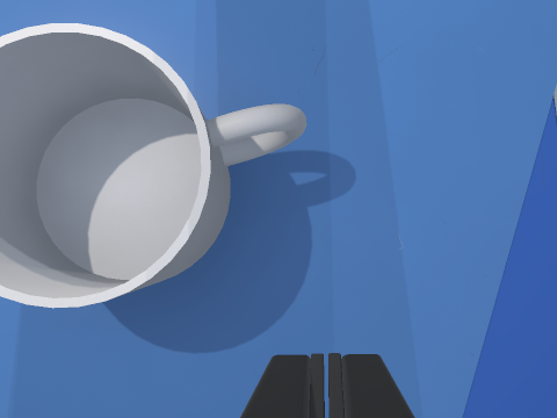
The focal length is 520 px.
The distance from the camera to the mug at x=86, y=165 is 0.247 m.
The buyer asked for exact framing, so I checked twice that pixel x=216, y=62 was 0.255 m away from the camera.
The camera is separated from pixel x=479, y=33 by 0.258 m.
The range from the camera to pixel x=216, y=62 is 0.255 m.
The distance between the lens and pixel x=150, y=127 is 0.249 m.
